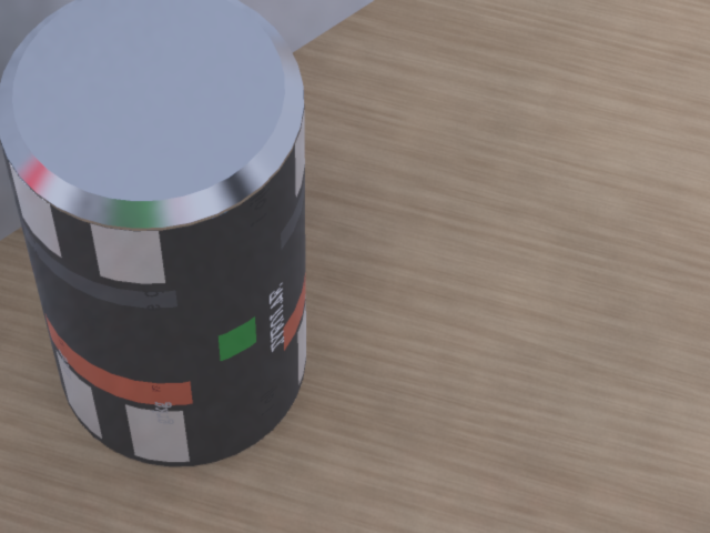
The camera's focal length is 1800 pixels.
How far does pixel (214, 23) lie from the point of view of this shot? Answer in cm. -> 39.1 cm.
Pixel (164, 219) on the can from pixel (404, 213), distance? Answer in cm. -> 15.4 cm.
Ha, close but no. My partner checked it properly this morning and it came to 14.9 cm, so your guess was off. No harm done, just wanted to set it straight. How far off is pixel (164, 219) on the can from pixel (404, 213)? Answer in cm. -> 14.9 cm.
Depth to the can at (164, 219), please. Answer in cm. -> 35.5 cm.
